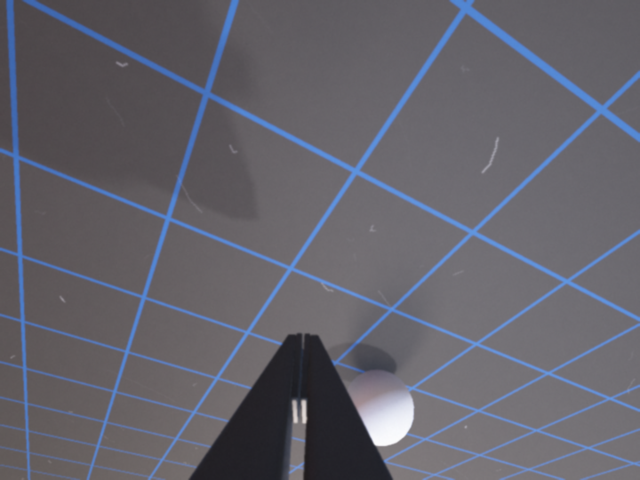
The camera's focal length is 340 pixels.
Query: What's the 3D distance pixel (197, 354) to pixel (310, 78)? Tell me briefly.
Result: 174 mm
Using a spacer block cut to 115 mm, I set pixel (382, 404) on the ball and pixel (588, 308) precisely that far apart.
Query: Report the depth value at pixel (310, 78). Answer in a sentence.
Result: It's 108 mm away.
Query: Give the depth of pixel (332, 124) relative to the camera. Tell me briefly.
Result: 117 mm from the camera.
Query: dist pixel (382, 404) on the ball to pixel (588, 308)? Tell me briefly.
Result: Based on your figure, 115 mm.
